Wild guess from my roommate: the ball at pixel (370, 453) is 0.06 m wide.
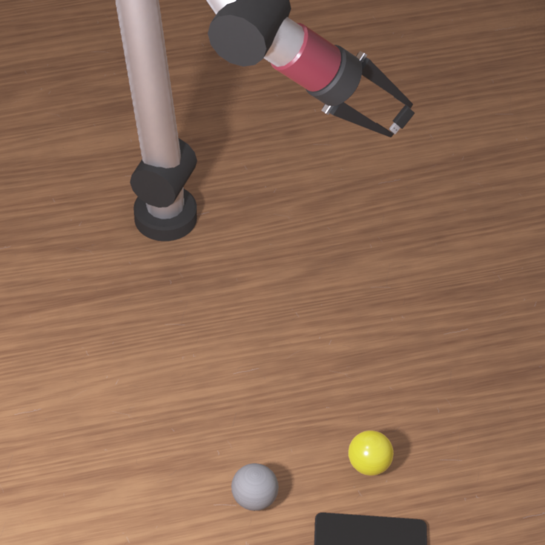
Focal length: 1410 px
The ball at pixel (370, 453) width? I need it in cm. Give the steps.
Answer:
Distance ≈ 201.1 cm
Edge pixels: (348, 452), (393, 452)
Span in pixels = 393 − 348 = 45 px
Physical span = distance × span in pixels / focal length = 201.1 × 45 / 1410 = 6.4 cm
